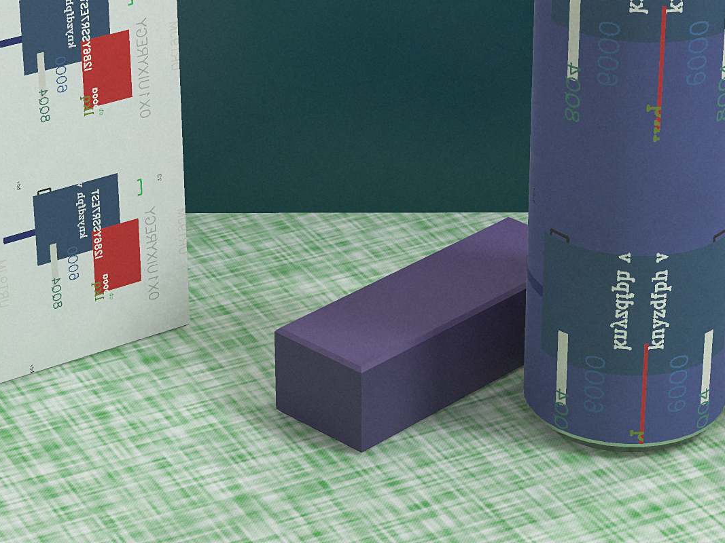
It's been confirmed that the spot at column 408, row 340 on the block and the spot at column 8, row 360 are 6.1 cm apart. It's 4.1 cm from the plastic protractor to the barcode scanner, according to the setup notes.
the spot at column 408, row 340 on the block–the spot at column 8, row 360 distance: 6.1 cm
